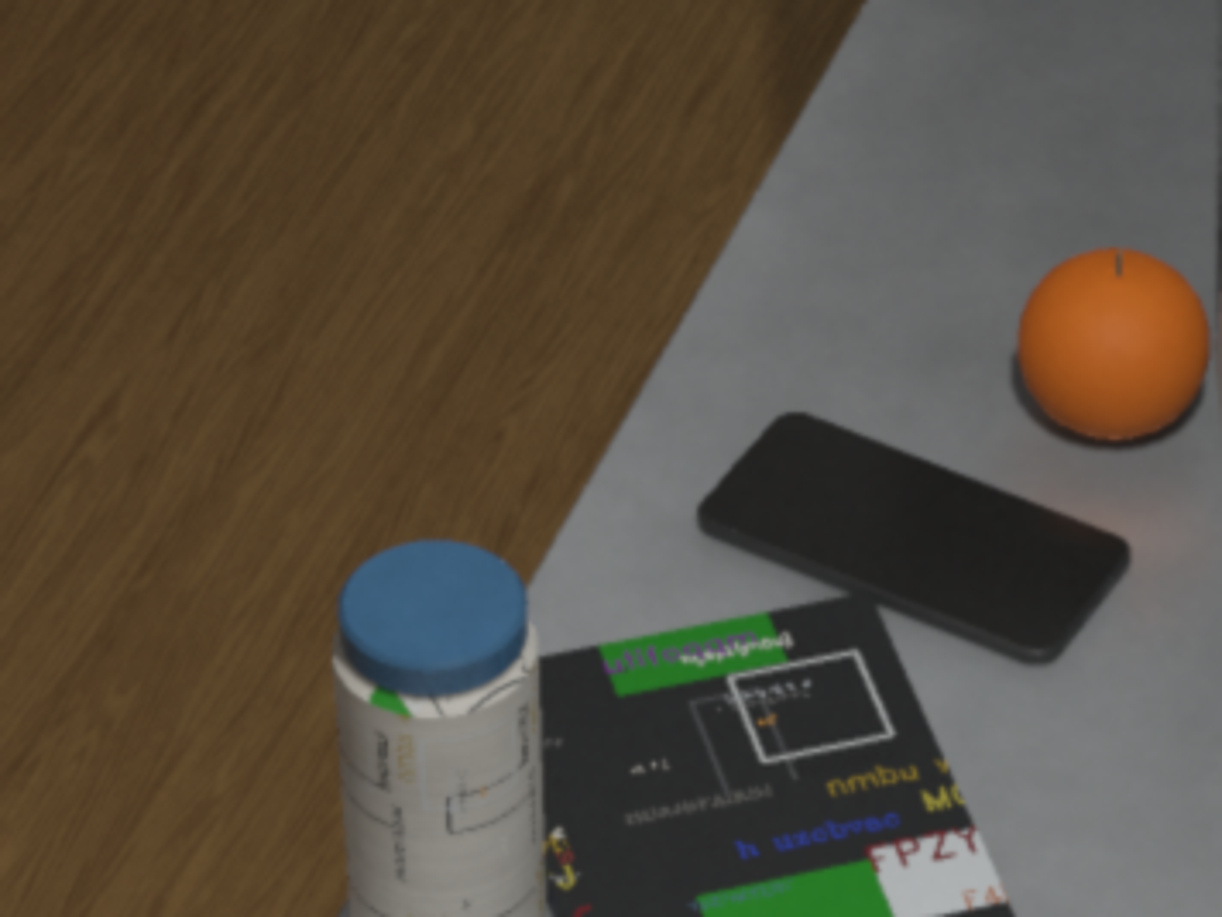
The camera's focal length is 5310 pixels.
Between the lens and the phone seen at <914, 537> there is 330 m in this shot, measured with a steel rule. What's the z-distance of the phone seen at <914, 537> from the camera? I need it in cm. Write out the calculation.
330 m can't be right, so I'll go by the picture.
Actual size: about 15.1 cm
Edges: (733, 464), (1097, 609)
Size in pixels = sqrt((1097 - 733)^2 + (609 - 464)^2) = 392 px
Depth = focal length * actual size / size in pixels = 5310 * 15.1 / 392 = 204.5 cm
